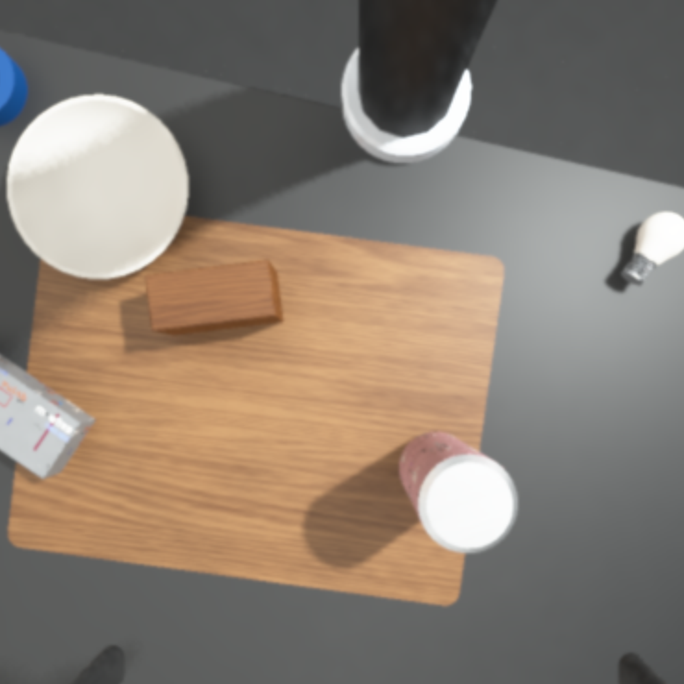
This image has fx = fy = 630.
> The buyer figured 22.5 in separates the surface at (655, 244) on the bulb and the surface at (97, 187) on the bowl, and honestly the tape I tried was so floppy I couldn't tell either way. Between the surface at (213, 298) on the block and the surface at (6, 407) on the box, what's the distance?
6.7 in
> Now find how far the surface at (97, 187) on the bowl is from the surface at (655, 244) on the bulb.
15.7 in
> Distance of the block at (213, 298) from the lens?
16.3 in
